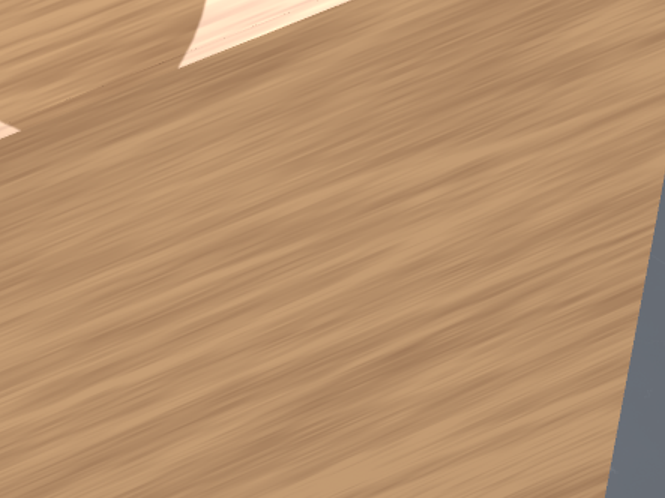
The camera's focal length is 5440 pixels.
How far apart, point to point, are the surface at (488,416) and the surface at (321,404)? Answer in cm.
7 centimetres
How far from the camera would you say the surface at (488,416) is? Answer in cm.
162 centimetres
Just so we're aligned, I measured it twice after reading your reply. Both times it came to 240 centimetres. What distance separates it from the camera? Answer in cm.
240 centimetres
